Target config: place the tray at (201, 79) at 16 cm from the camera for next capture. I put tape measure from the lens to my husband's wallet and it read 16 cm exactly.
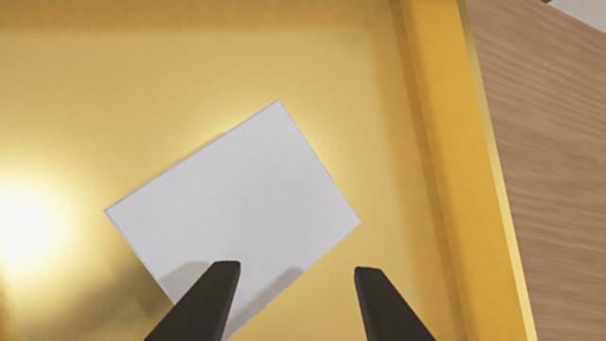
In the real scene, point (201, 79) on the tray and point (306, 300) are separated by 12 cm, point to point.
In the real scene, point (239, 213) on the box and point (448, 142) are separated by 13 cm, point to point.
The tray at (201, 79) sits 18 cm from the camera.
